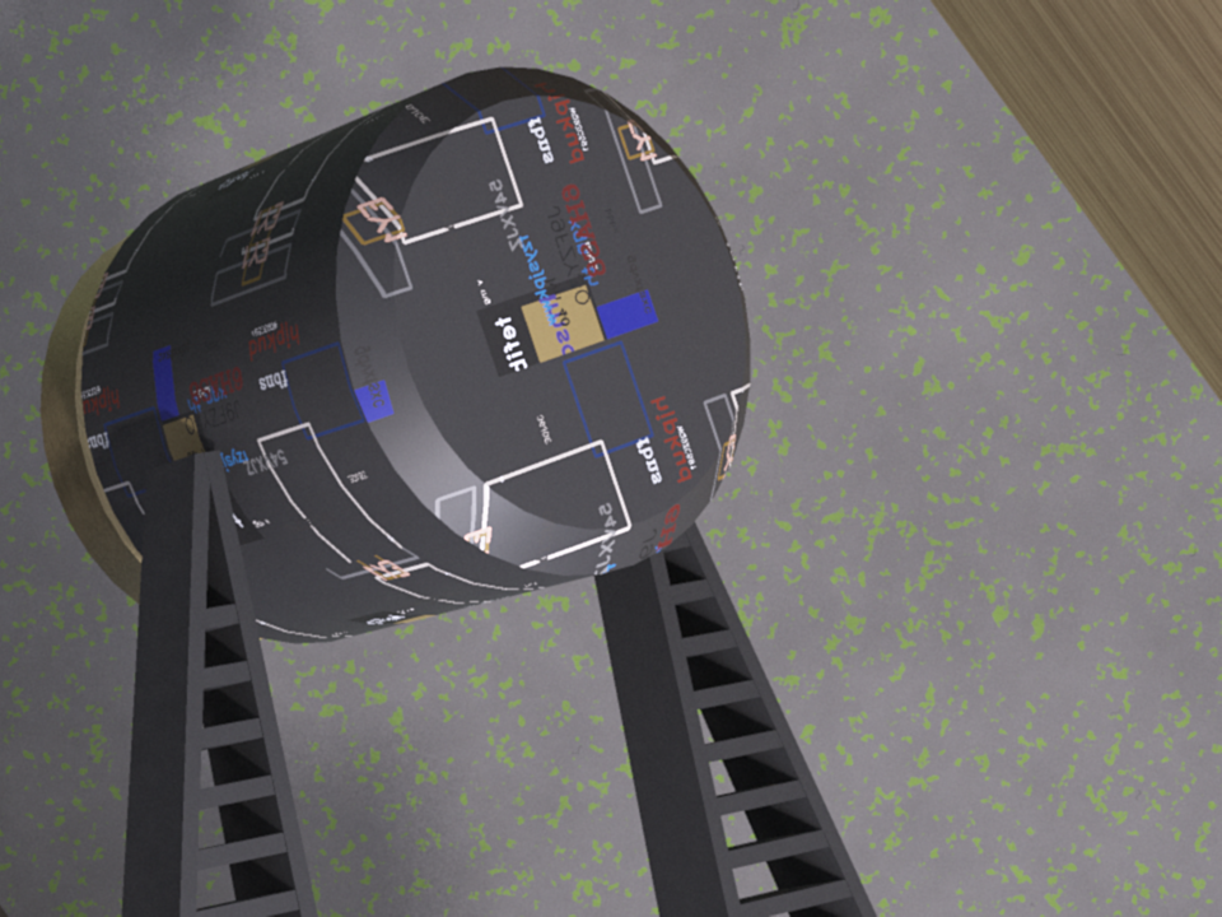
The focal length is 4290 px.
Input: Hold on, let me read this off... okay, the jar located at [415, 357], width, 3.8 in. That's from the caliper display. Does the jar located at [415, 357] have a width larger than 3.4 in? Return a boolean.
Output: true
